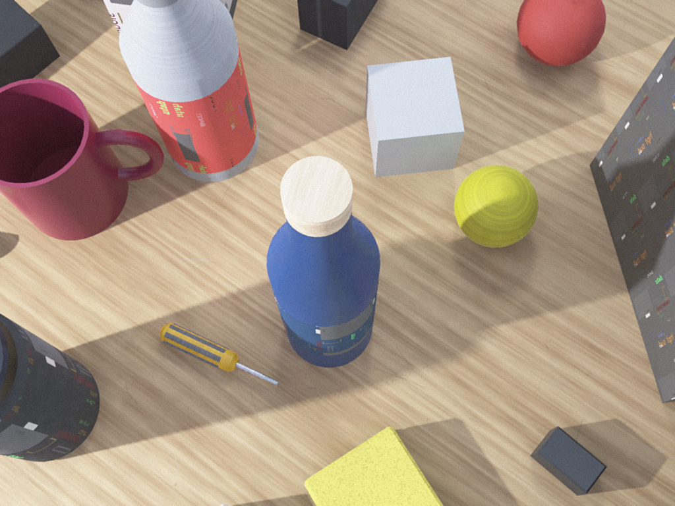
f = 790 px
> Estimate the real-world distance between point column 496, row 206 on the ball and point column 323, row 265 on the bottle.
183 mm
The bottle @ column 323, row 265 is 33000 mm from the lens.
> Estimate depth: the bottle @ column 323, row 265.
That 33000 mm doesn't fit this picture. I'd estimate 372 mm.
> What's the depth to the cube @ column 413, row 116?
531 mm
